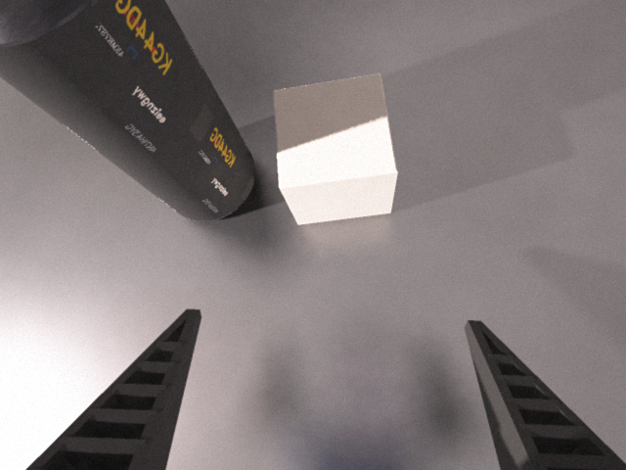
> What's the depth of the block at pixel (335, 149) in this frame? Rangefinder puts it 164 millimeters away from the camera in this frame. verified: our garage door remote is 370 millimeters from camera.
164 millimeters
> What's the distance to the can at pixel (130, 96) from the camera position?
118 millimeters
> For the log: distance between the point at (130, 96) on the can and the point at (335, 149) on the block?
79 millimeters
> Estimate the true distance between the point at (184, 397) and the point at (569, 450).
157 millimeters
